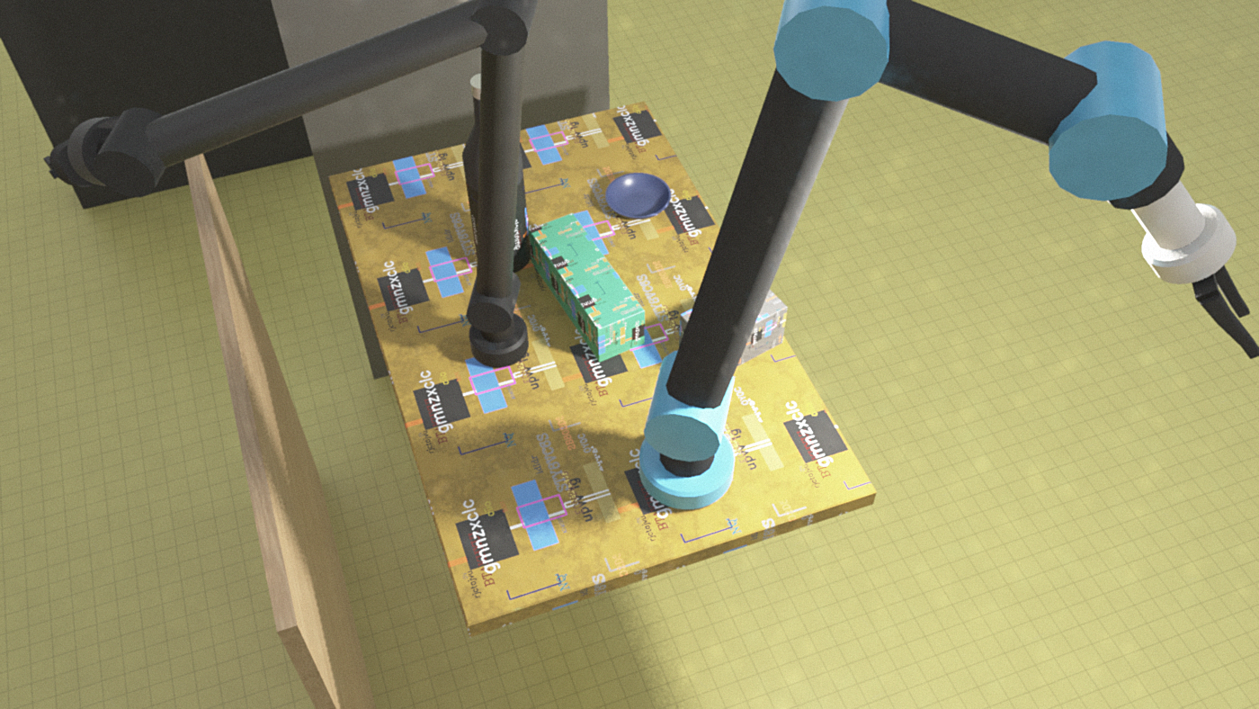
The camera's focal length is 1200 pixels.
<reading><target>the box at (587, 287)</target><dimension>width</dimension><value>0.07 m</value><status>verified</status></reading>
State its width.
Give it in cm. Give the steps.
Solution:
Physical size = 7.0 cm (as stated)
Answer: 7.0 cm
